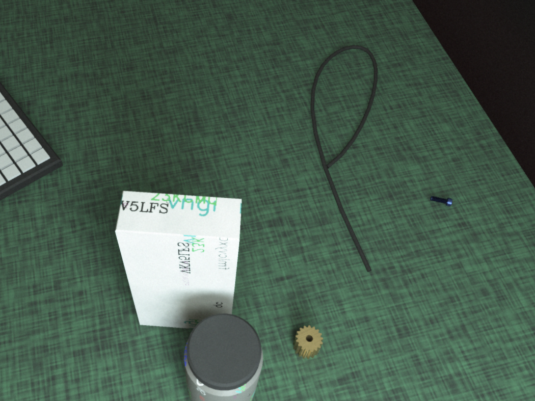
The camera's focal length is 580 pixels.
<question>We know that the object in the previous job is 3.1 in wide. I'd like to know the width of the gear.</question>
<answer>1 in</answer>
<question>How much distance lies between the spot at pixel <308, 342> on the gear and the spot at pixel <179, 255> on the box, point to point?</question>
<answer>7.2 in</answer>
